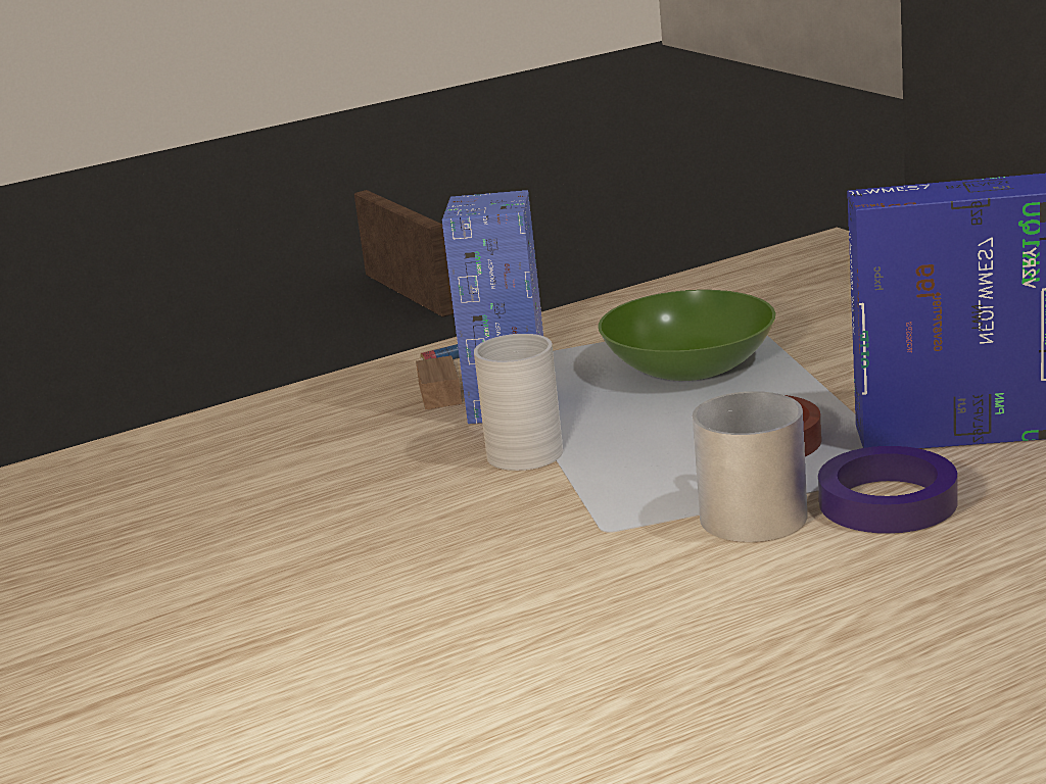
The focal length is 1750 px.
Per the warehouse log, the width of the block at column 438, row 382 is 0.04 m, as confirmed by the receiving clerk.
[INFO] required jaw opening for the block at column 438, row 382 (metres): 0.04
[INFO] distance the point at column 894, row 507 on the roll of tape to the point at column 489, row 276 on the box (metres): 0.46
